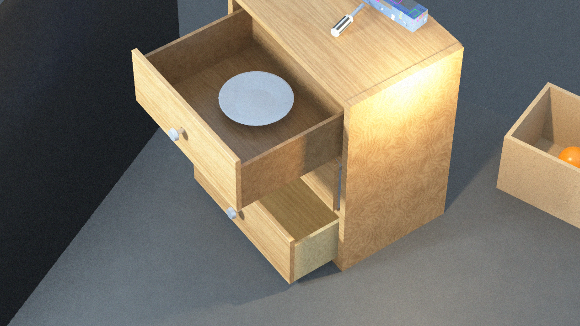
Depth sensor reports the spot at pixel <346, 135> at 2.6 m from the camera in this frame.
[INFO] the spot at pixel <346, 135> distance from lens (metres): 2.6
